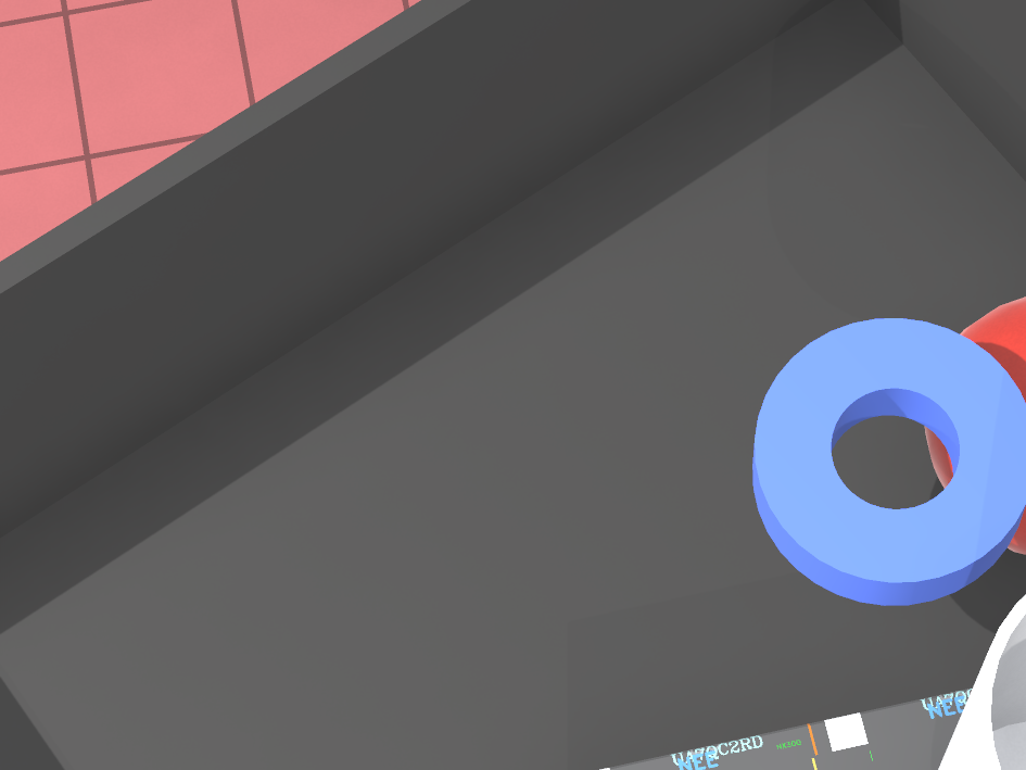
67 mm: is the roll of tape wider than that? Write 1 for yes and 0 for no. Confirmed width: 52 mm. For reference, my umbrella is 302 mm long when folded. 0
